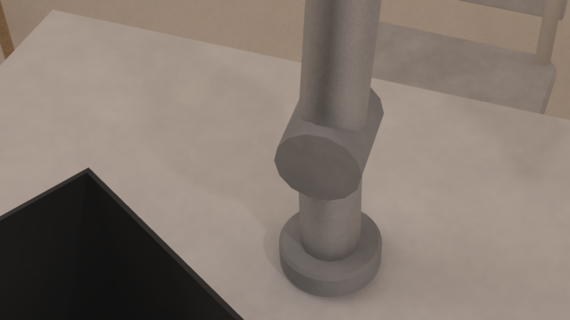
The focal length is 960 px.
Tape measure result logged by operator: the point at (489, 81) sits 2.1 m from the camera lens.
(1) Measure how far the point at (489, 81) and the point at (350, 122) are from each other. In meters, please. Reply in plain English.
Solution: A string stretched from the point at (489, 81) to the point at (350, 122) would measure 1.054 m.
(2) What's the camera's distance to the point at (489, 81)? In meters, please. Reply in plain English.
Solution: The point at (489, 81) is at a depth of 2.1 m.
